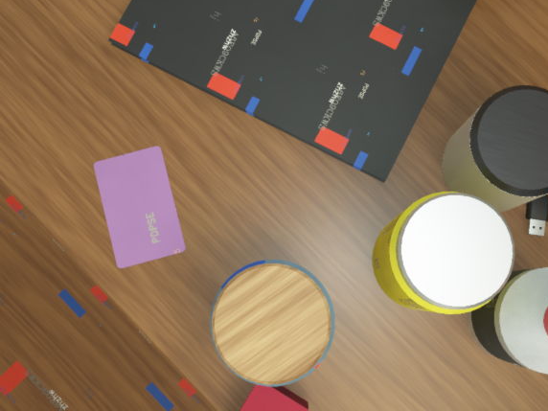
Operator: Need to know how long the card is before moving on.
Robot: Looks like 3.3 in.
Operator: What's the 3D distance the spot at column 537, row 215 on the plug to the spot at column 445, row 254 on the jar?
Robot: Close to 6.6 in.
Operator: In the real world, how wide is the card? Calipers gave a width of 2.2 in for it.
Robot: That's given as 2.2 in.
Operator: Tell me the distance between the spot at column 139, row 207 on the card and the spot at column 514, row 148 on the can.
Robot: Straight line: 11.8 in.
